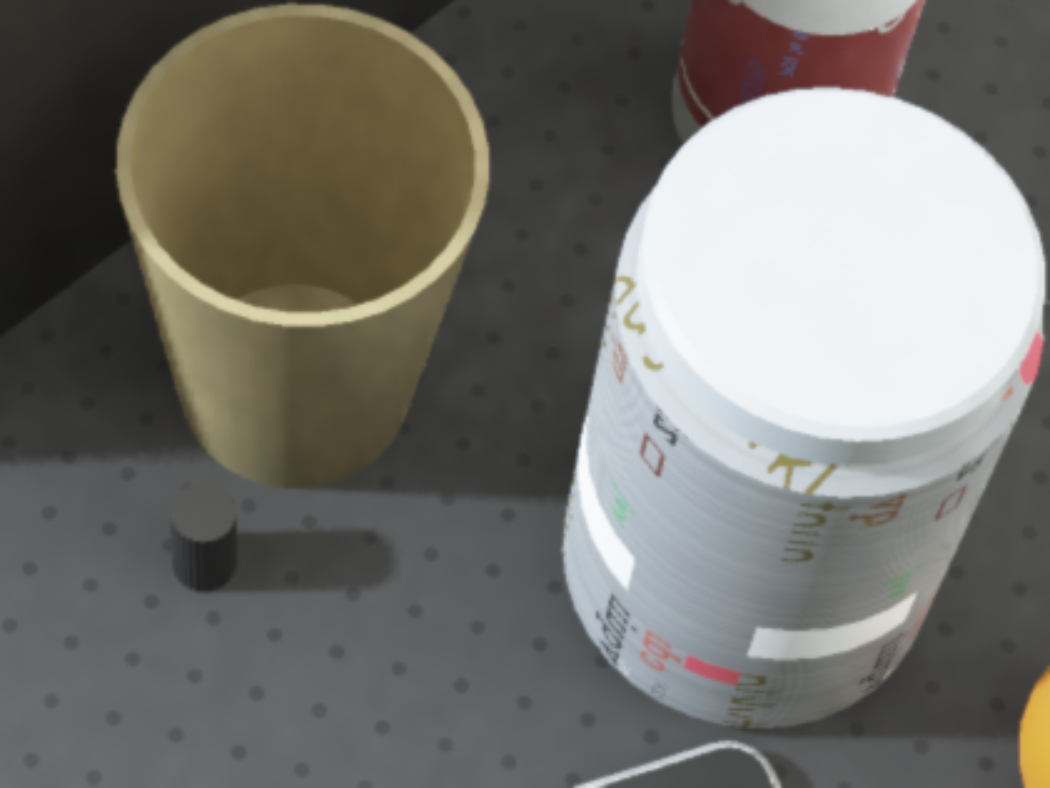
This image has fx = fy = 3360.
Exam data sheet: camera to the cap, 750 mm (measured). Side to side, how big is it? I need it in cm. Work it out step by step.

Depth ≈ 75.0 cm (your figure)
Edges: (173, 537), (235, 537)
Span in the image = 235 − 173 = 62 px
Physical span = depth × span in the image / focal length = 75.0 × 62 / 3360 = 1.4 cm
